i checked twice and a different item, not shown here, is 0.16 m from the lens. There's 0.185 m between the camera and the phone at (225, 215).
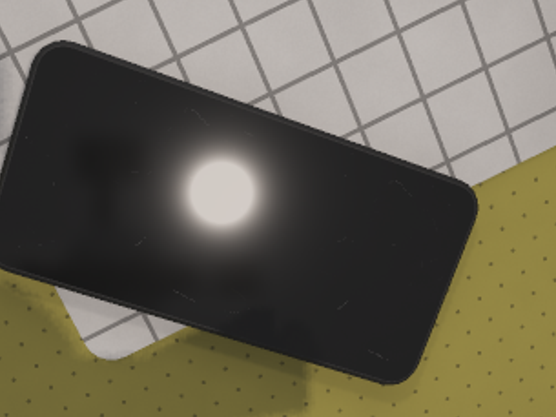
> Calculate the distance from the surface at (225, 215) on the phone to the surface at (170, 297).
approximately 0.027 m
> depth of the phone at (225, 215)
0.185 m
